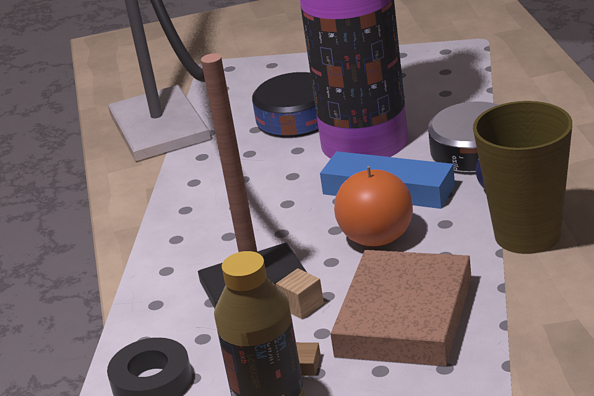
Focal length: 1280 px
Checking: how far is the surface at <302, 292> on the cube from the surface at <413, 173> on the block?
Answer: Roughly 19.6 cm in a straight line.
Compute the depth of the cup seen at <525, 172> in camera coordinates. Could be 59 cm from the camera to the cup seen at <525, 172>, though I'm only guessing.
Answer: Approximately 102.8 cm.
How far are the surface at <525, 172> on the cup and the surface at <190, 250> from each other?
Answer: roughly 31.6 cm
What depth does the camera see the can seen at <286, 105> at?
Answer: 129.4 cm from the camera.
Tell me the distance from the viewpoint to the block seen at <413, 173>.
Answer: I'd estimate 117.1 cm.
